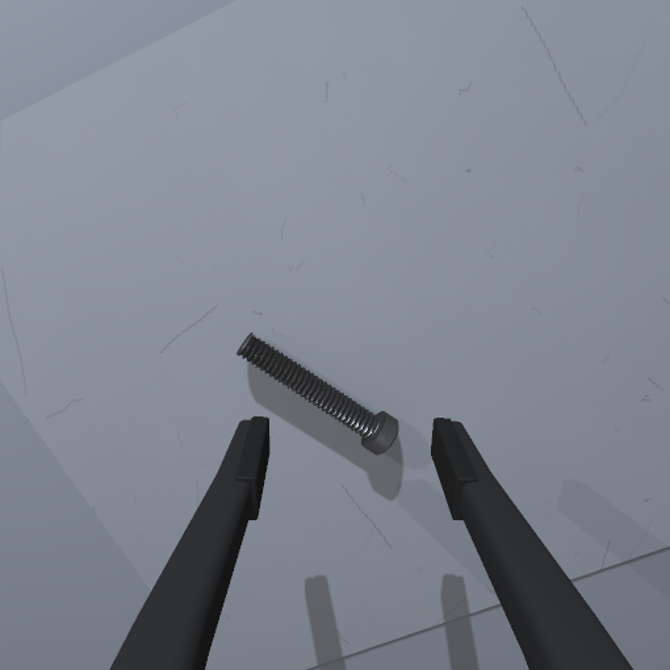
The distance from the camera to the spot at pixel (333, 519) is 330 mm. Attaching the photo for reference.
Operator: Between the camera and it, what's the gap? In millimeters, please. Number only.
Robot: 330
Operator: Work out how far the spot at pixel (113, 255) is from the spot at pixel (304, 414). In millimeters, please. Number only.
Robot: 133
